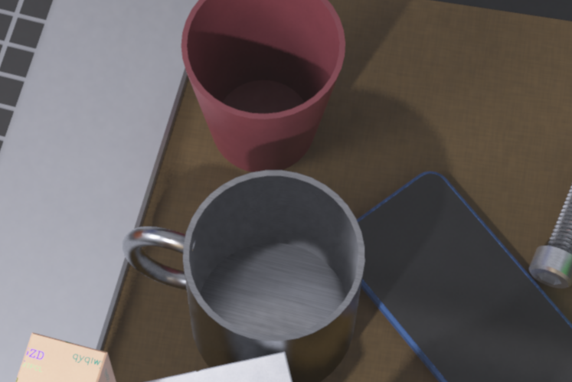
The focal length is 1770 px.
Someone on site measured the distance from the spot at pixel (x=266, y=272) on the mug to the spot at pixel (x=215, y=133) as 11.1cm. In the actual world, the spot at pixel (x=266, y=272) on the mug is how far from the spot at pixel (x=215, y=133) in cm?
11.1cm
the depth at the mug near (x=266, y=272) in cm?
132cm
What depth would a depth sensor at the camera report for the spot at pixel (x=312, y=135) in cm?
132cm
